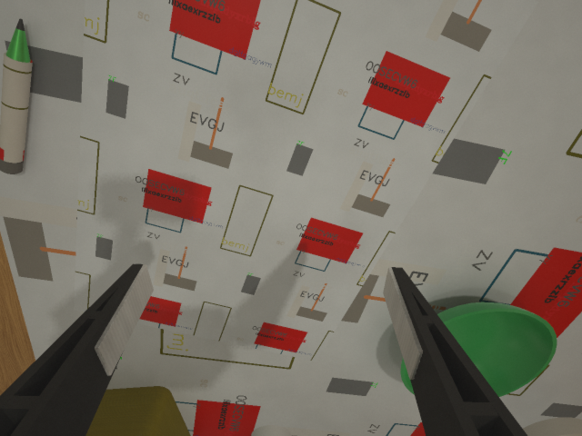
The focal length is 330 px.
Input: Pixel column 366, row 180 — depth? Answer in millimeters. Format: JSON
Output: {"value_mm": 215}
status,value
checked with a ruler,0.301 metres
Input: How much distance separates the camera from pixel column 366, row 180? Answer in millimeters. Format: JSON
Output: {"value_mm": 301}
